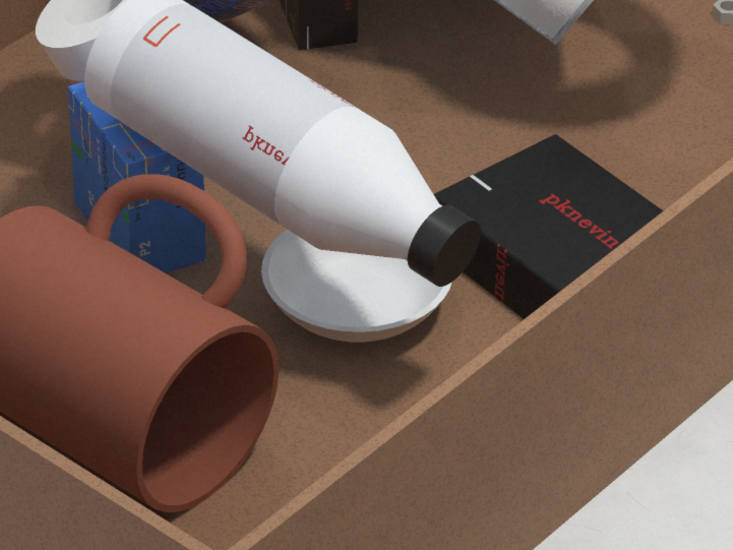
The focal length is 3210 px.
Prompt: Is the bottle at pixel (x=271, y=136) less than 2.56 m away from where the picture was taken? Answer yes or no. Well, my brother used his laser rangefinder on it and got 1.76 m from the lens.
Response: Yes

